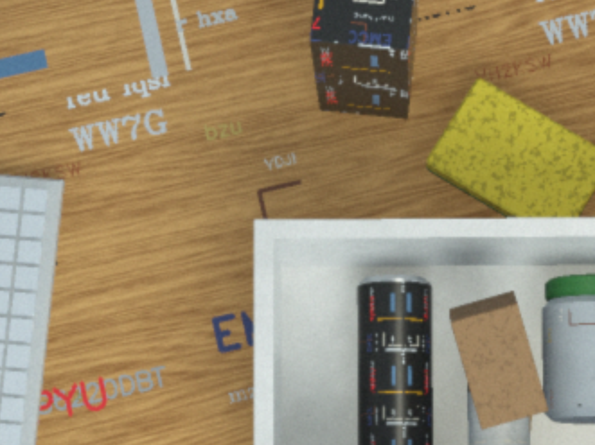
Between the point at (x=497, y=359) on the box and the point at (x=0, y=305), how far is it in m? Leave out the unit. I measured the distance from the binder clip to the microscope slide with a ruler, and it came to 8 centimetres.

0.38

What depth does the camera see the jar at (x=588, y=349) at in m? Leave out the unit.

1.78

